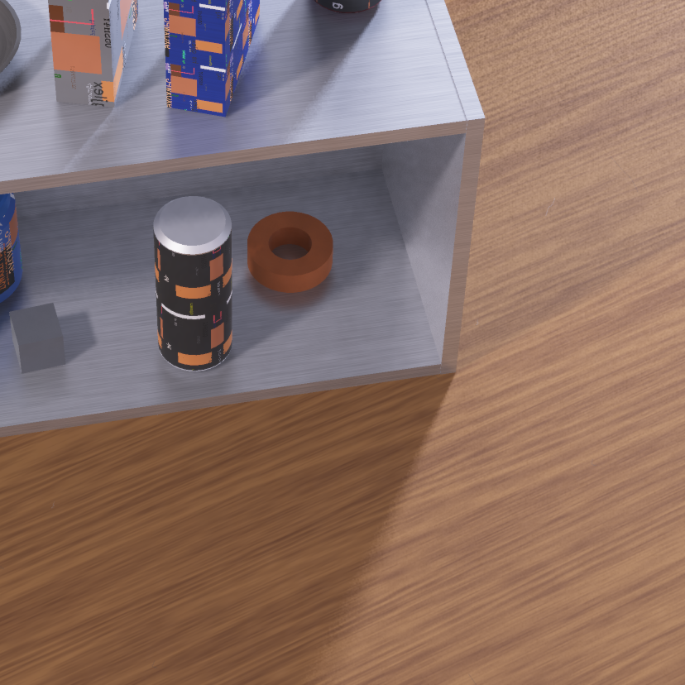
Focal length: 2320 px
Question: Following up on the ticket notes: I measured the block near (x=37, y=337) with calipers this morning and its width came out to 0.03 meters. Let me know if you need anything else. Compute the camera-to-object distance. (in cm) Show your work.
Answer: True span ≈ 3.0 cm, as given
Edge pixels: (13, 343), (61, 332)
Apparent span = √((61 − 13)² + (343 − 332)²) = 49 px
Distance from the camera = focal length × true span ÷ apparent span = 2320 × 3.0 ÷ 49 = 142.0 cm
